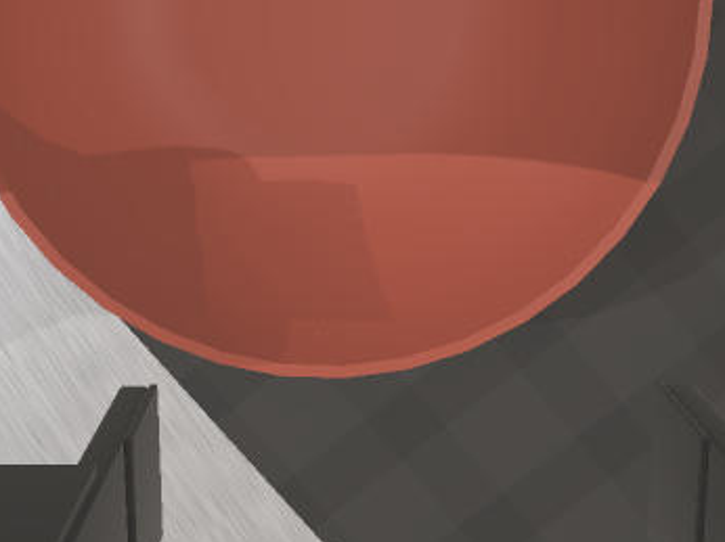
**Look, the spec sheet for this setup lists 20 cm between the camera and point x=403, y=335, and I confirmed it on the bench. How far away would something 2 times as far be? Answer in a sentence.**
Going by the figure you gave, it's 40 cm.

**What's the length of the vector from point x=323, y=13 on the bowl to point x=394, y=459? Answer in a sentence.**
From point x=323, y=13 on the bowl to point x=394, y=459 it is 9.6 cm.

